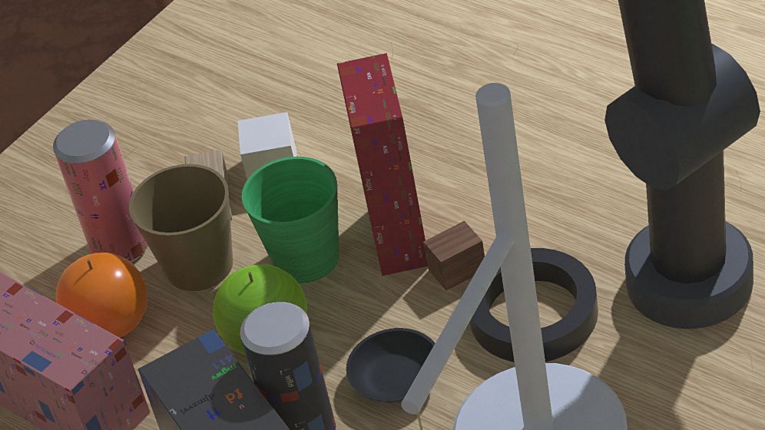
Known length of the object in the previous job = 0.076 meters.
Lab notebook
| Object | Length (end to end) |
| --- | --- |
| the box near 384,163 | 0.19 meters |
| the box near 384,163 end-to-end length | 0.19 meters |
